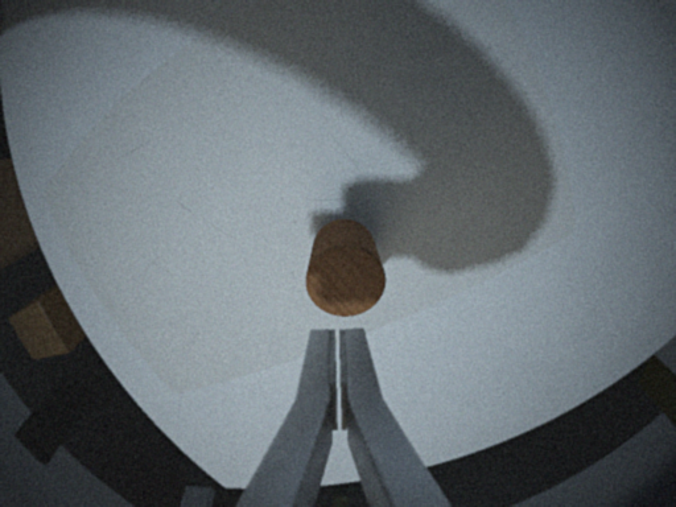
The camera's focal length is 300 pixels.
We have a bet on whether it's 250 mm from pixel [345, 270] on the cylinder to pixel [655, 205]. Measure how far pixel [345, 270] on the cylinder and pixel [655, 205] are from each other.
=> 311 mm.
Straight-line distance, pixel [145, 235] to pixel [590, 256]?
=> 345 mm.
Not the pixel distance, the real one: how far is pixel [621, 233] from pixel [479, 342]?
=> 167 mm.
